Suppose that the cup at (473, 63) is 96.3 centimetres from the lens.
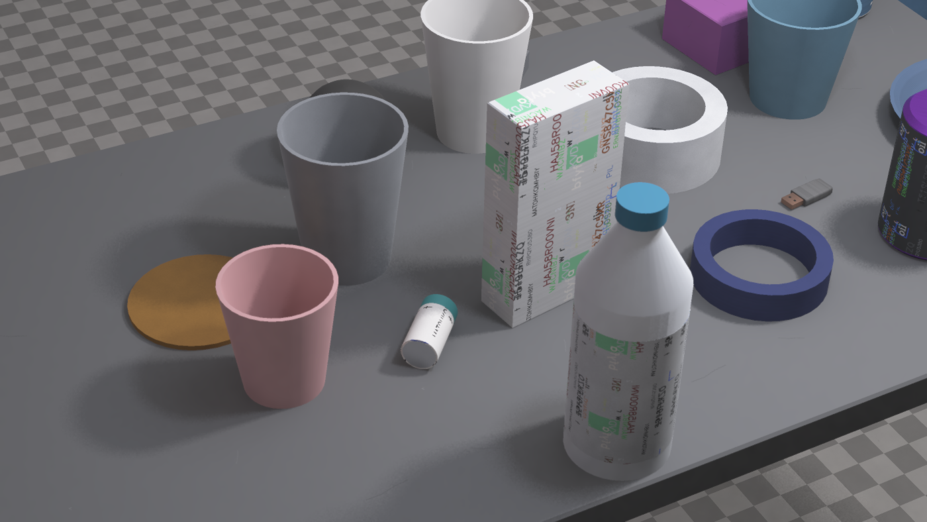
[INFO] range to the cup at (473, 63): 96.3 centimetres
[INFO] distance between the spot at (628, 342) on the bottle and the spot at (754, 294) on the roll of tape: 16.7 centimetres
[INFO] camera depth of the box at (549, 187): 83.8 centimetres
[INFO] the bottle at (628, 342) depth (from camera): 73.8 centimetres
